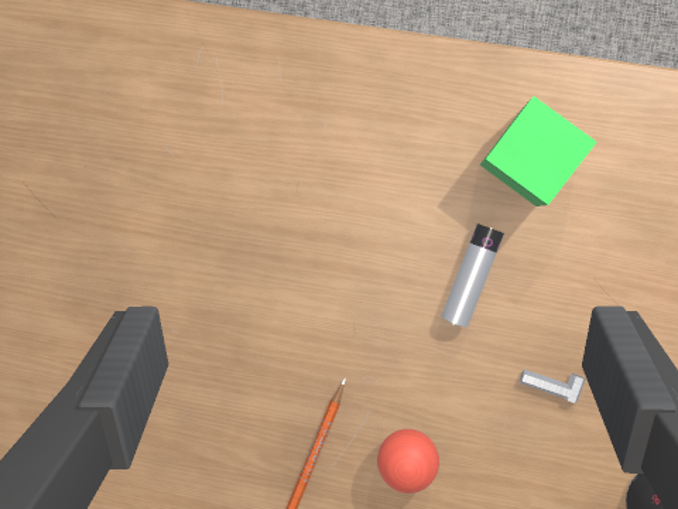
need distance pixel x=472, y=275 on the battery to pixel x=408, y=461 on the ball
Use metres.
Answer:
0.122
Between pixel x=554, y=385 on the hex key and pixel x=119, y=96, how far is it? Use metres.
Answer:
0.347
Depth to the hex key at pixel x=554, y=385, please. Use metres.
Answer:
0.454
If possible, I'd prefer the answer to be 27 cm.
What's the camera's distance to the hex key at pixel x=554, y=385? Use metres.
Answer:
0.454
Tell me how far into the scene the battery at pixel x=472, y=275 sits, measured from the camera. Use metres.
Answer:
0.447
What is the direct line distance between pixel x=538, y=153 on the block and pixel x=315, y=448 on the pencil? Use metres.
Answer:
0.239
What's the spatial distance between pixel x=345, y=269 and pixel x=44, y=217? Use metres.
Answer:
0.213
